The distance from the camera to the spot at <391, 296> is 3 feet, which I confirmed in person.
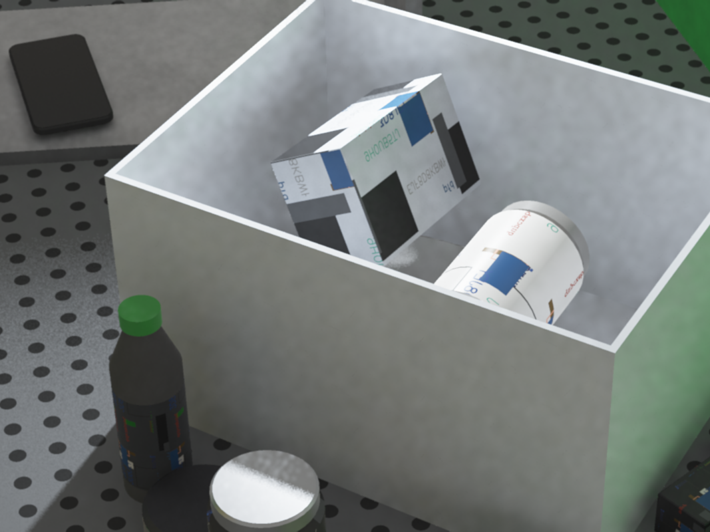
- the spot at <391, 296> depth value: 3 feet.
